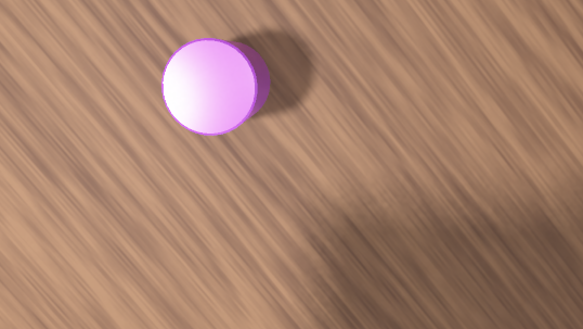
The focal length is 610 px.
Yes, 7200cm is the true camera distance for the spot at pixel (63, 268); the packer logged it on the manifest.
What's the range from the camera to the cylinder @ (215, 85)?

about 21cm

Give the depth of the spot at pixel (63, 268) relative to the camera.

7200cm can't be right. It looks like about 27cm.

